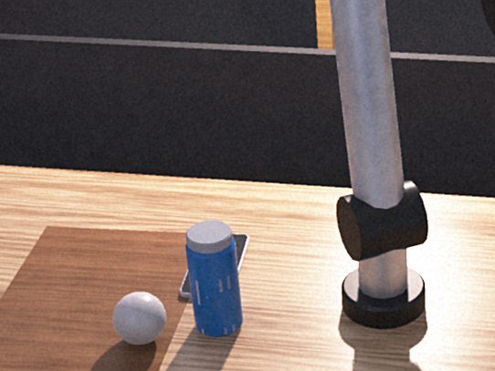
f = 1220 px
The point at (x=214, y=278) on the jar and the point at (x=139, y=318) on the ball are 0.11 m apart.
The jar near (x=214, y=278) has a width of 0.06 m.
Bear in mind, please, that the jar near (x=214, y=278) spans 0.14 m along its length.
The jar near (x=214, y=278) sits 1.38 m from the camera.
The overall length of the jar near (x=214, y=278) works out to 0.14 m.
